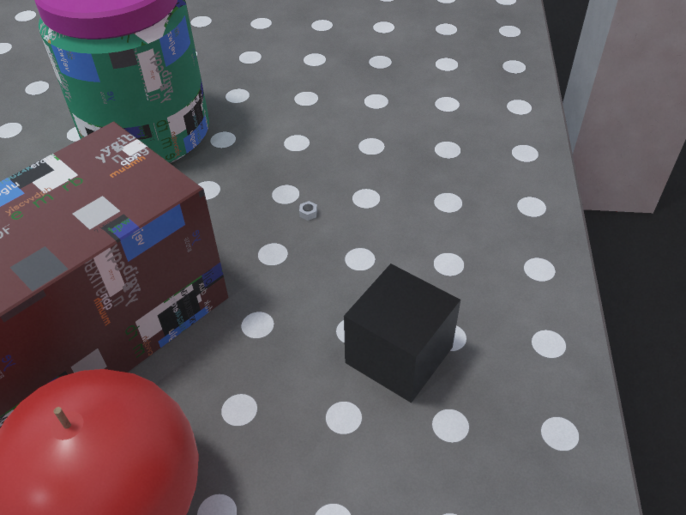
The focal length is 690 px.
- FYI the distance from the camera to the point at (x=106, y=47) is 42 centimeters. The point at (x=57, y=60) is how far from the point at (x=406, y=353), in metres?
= 0.288
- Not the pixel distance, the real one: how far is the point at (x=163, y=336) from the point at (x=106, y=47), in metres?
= 0.178
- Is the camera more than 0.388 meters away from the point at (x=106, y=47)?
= yes
